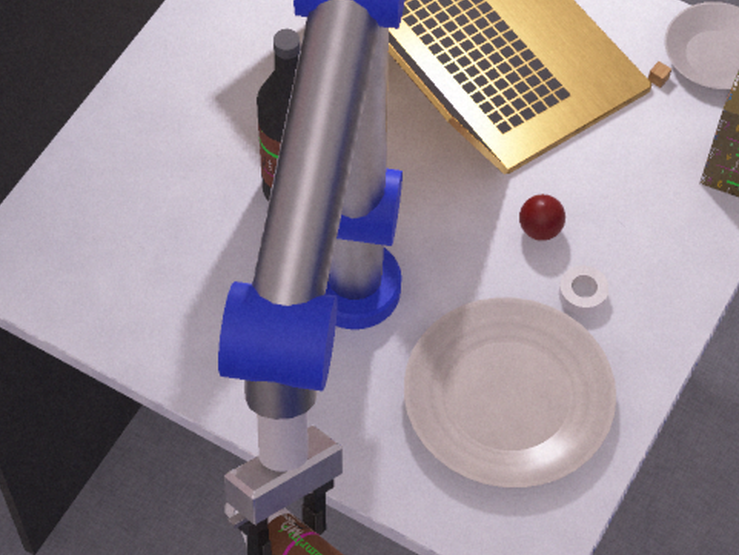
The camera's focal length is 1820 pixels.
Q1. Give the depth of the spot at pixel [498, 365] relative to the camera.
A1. 2.18 meters

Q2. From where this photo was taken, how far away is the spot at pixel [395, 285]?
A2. 2.2 meters

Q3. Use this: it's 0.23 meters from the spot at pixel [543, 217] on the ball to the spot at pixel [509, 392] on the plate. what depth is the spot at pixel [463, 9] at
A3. 2.49 meters

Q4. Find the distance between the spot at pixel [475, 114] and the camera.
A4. 2.4 meters

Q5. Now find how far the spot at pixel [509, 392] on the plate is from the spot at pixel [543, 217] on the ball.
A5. 0.23 meters

